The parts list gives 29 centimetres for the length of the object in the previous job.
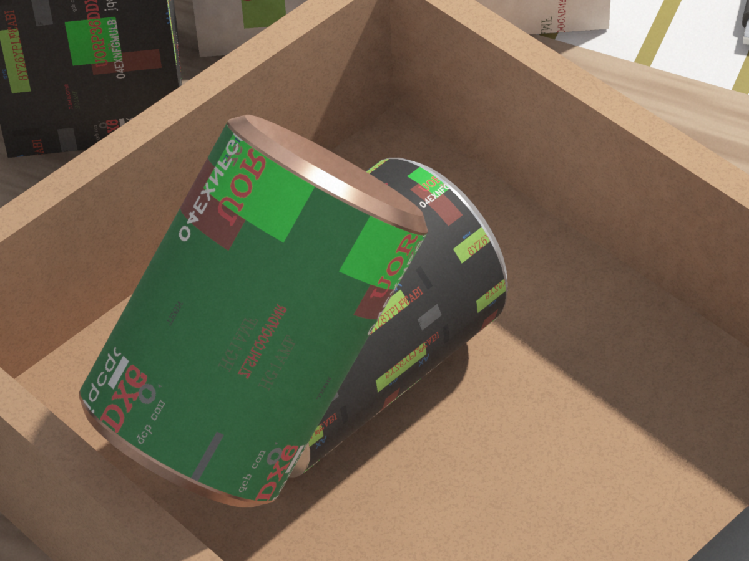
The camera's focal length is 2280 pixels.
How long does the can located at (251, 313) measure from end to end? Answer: ~12 centimetres
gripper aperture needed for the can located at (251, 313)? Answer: ~7 centimetres
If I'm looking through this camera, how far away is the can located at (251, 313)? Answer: ~71 centimetres
